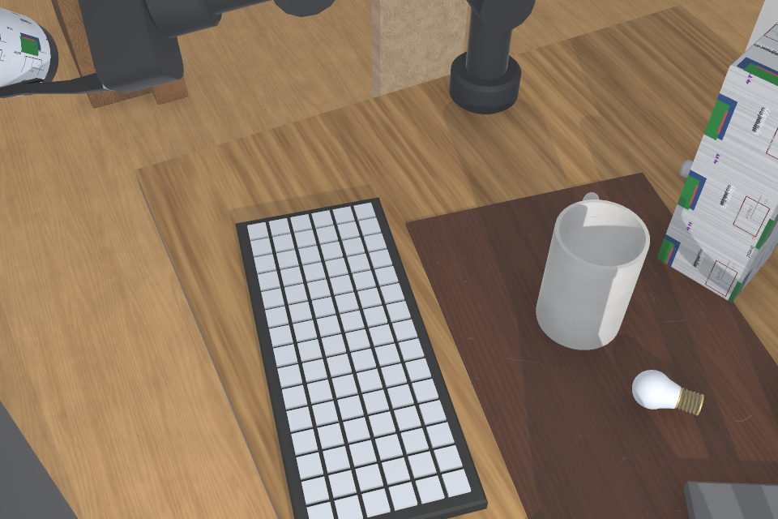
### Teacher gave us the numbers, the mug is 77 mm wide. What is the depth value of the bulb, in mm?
about 718 mm

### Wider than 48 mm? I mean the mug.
yep

